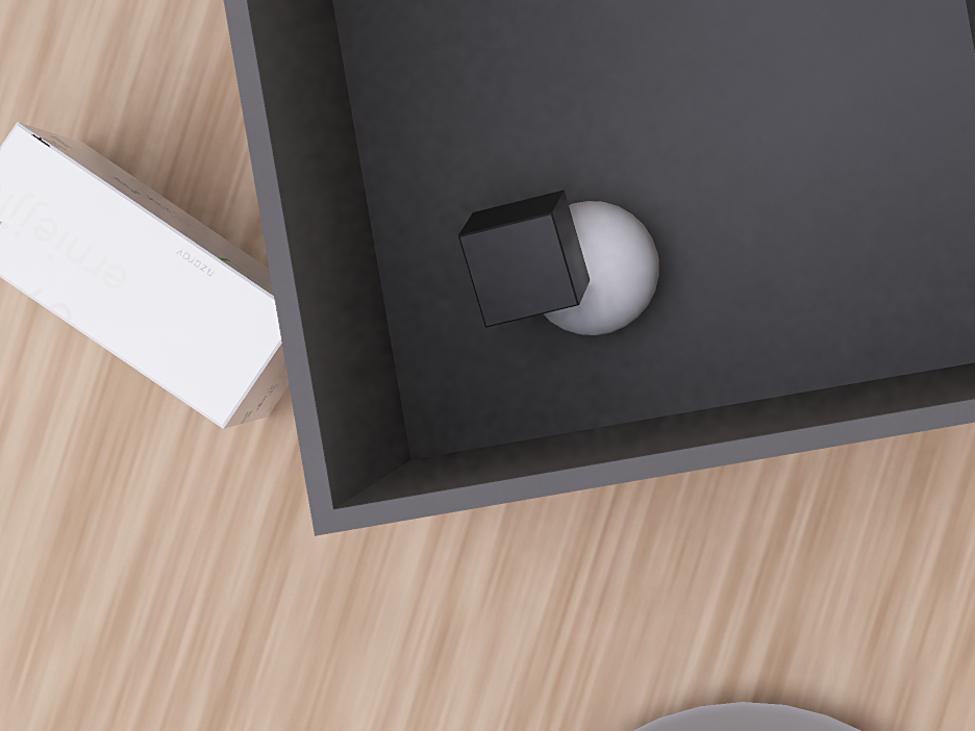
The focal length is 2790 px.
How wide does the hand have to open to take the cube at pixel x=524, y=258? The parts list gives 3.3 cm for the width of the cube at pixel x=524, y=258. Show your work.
Physical span = 3.3 cm (your figure)
So the width is 3.3 cm.
